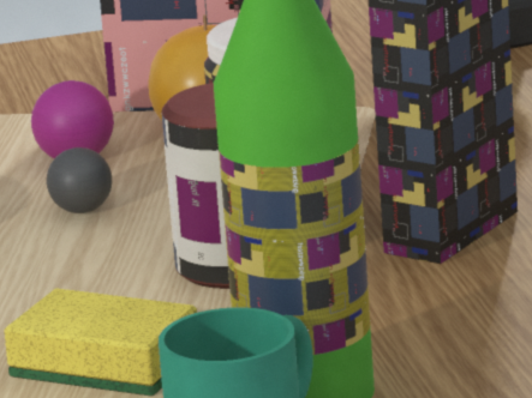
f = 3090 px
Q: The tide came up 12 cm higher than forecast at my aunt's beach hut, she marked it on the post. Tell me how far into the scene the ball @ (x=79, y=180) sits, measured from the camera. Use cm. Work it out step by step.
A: Real span ≈ 4.2 cm
Edges: (56, 203), (101, 157)
Span in pixels = √((101 − 56)² + (203 − 157)²) = 64 px
Distance from the camera = focal length × real span / span in pixels = 3090 × 4.2 / 64 = 202.8 cm
